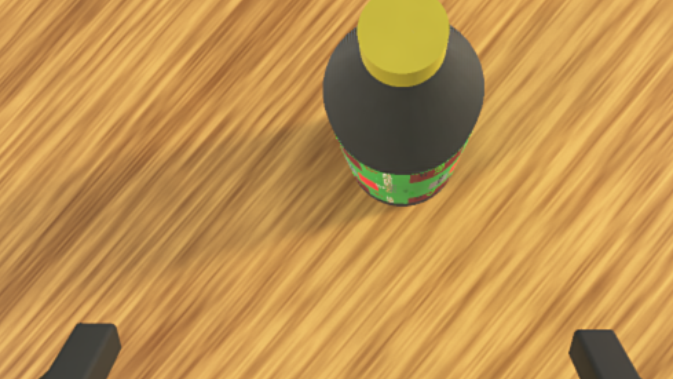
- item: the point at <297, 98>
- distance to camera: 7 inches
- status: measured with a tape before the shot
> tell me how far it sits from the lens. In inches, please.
7 inches
